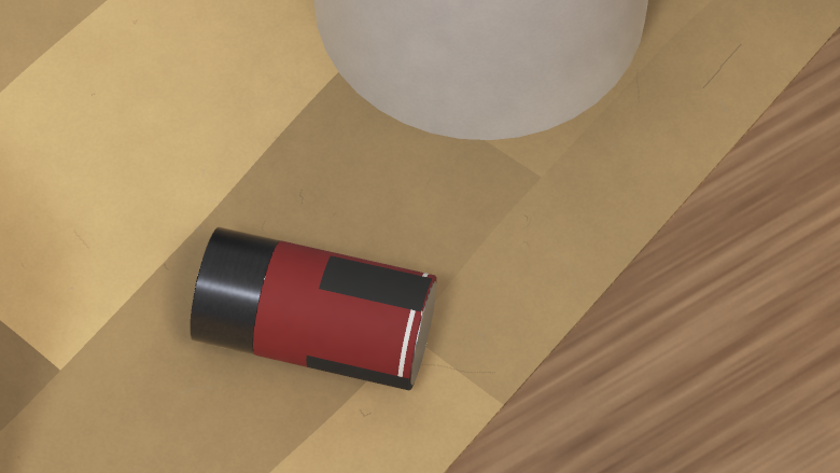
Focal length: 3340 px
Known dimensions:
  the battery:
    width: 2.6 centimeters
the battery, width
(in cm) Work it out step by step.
Actual size ≈ 2.6 cm (as stated)
So the width is 2.6 cm.
